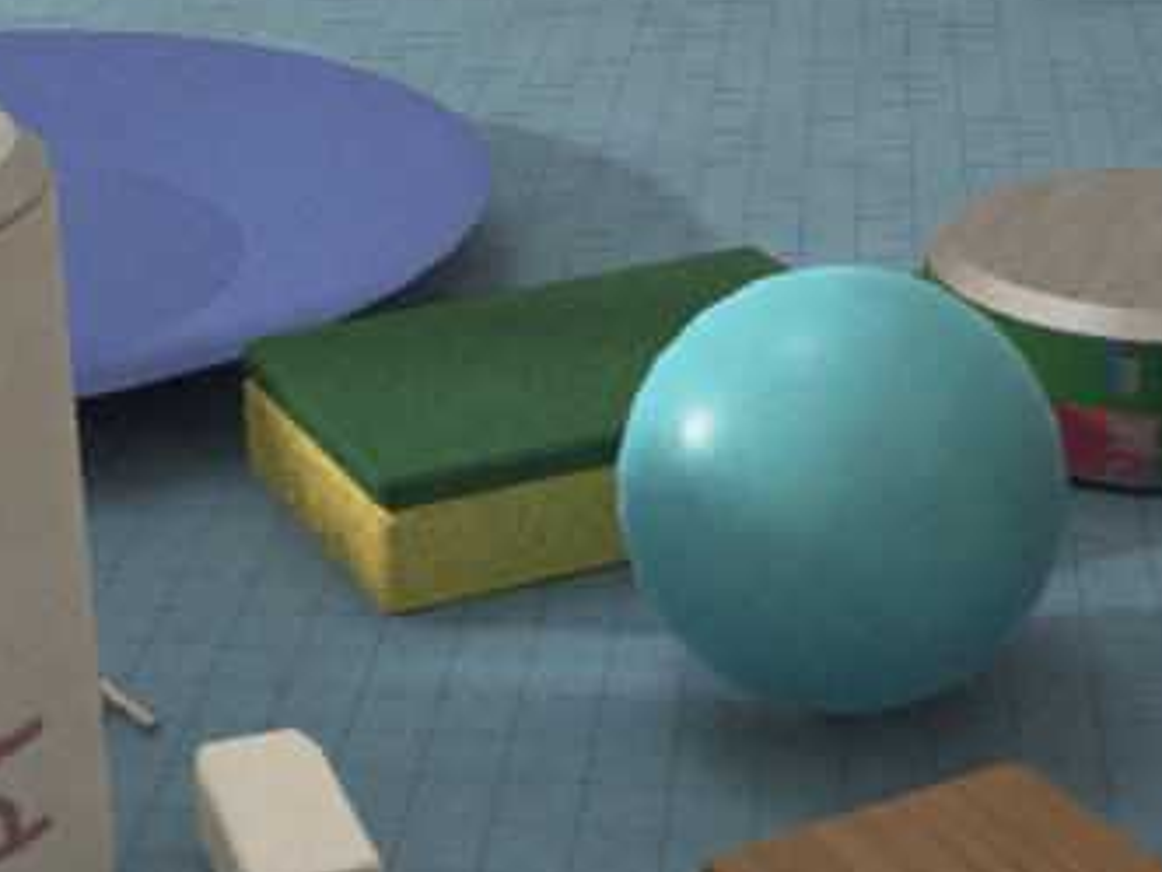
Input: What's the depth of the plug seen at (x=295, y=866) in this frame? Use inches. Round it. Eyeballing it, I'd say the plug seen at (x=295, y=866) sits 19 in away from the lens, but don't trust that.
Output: 14
